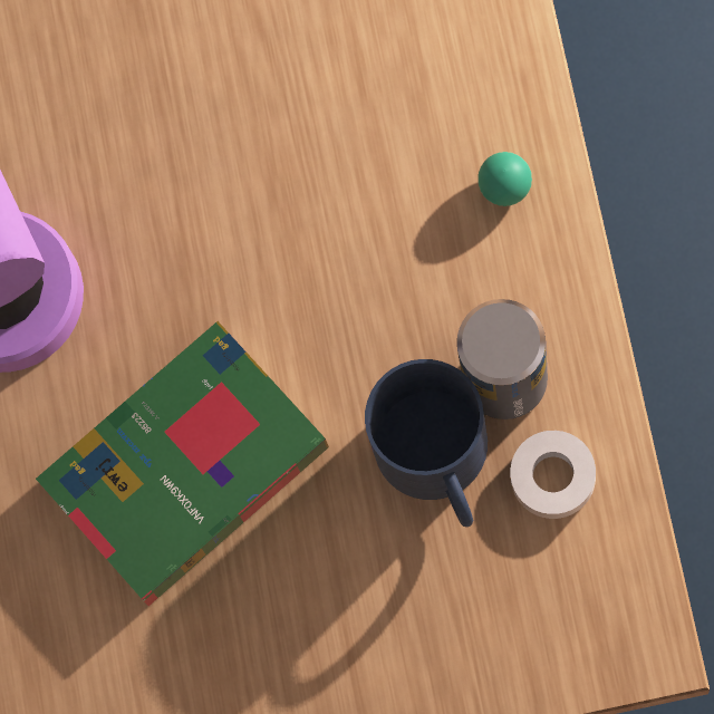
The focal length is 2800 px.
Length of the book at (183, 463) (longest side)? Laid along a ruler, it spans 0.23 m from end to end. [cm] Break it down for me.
Real size = 23.0 cm (as stated)
So the length is 23.0 cm.
